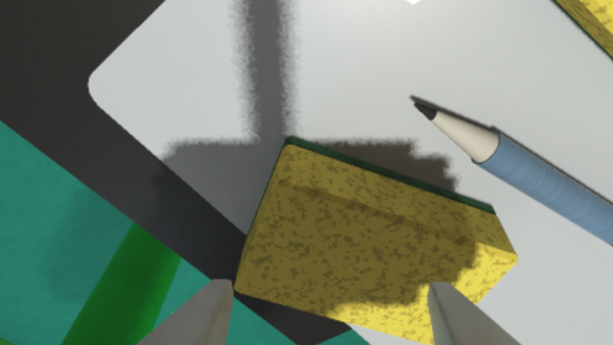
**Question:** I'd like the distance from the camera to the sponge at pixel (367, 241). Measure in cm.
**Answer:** 16.1 centimeters

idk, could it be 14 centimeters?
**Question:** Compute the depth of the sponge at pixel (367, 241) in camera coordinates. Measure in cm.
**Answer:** 16.1 centimeters

